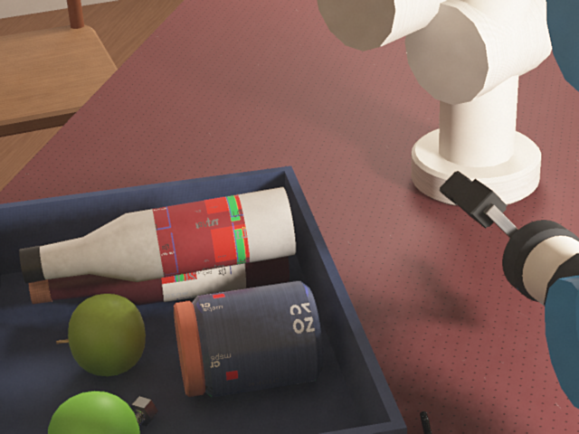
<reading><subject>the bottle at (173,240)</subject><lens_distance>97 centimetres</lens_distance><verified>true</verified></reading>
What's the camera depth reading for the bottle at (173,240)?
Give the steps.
Depth = 97.0 cm, as given
No estimate is needed, so the answer is 97.0 cm.
